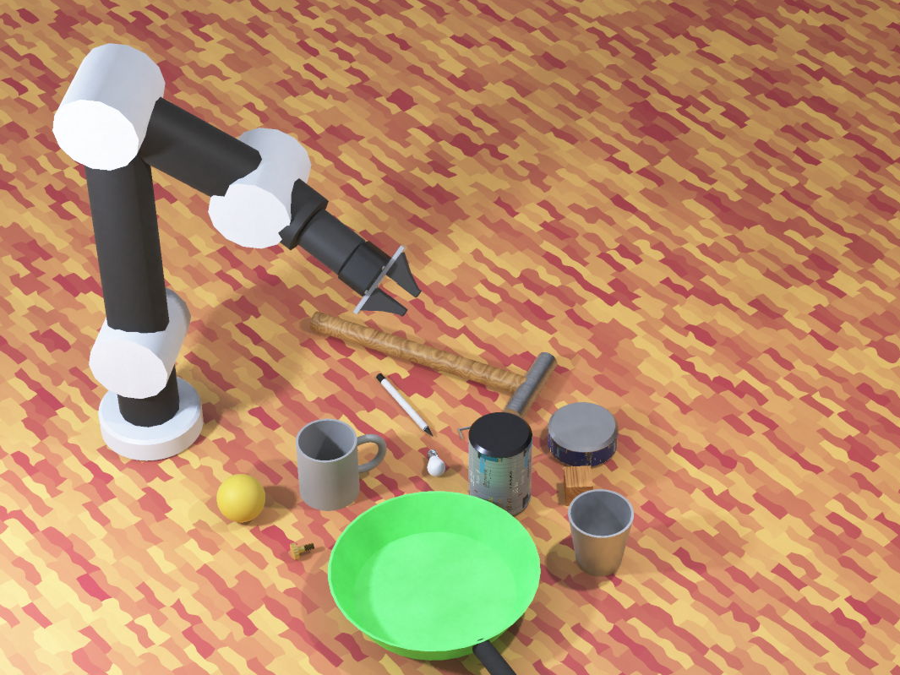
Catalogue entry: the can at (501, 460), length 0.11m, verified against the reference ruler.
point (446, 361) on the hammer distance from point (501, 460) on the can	0.26m
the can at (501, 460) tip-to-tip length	0.11m
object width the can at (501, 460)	0.07m
